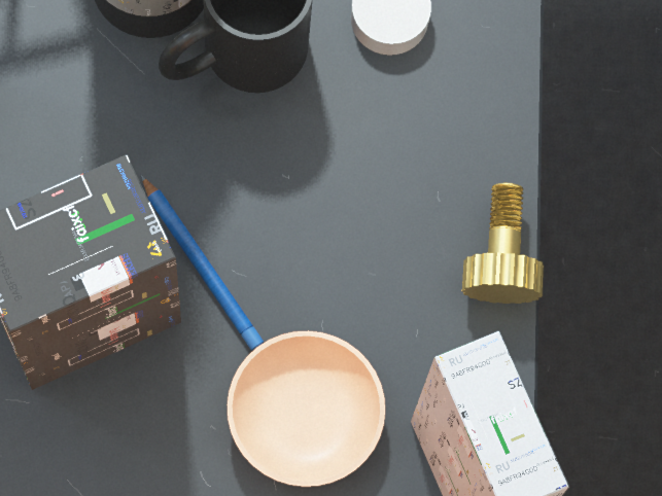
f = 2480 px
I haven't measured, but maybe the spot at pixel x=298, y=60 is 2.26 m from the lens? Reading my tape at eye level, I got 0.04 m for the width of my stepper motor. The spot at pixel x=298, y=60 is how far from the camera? 1.53 m
